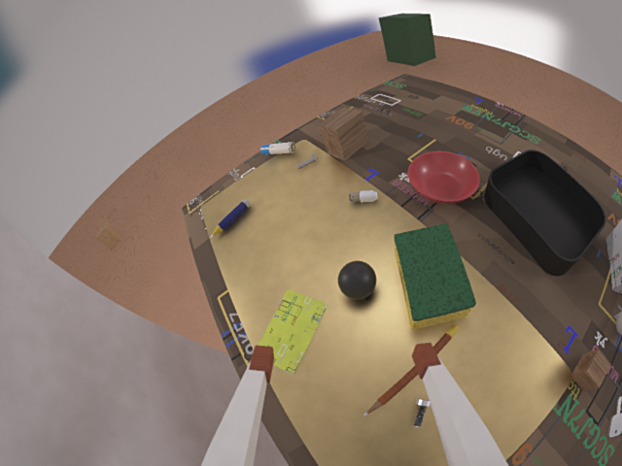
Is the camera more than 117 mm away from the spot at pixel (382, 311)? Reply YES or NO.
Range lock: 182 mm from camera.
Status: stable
YES
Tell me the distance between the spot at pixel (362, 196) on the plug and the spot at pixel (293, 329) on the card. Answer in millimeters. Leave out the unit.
143
